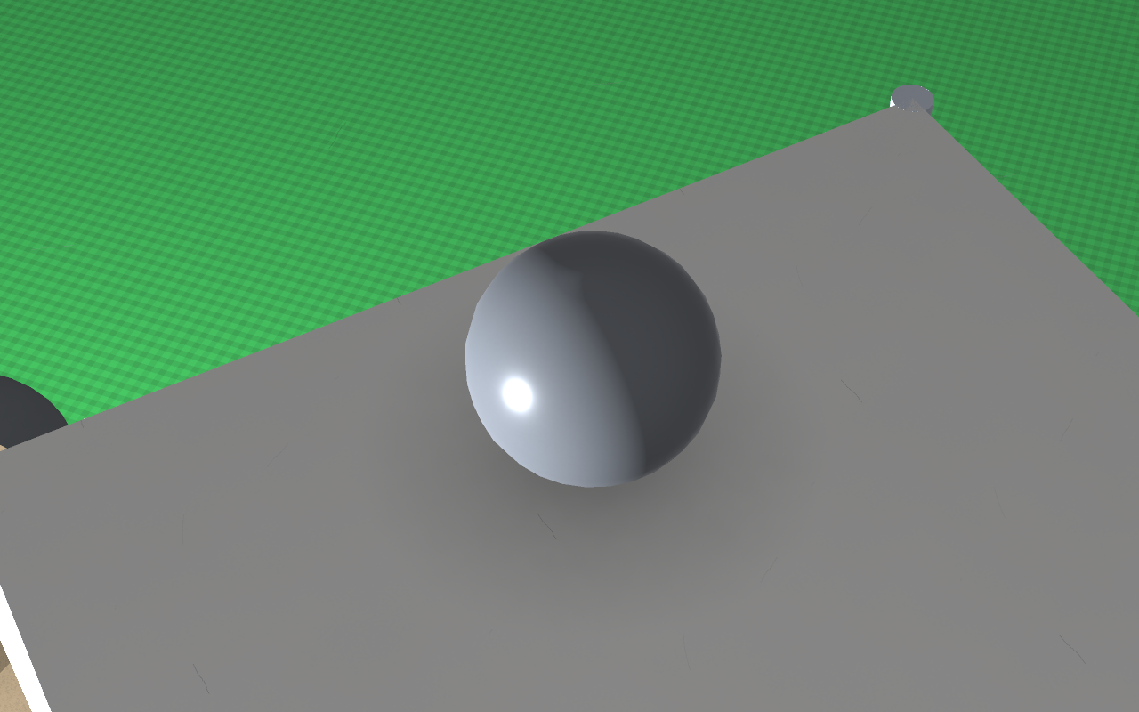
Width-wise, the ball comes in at 6.5 cm.
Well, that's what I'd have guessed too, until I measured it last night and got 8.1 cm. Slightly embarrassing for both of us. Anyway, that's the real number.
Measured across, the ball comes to 8.1 cm.
